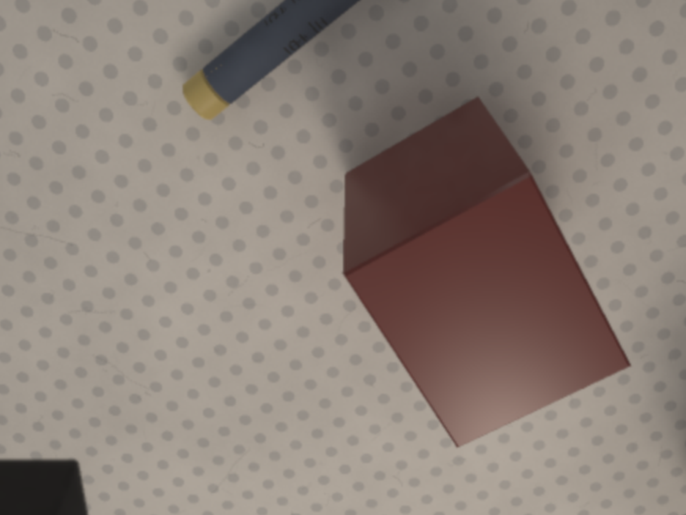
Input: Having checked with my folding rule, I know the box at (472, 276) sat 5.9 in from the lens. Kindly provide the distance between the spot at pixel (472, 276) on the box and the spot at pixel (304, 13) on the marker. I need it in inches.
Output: 3 in
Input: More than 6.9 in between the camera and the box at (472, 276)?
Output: No
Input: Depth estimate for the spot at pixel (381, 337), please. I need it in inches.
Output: 9 in
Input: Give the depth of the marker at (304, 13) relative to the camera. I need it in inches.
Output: 7.3 in
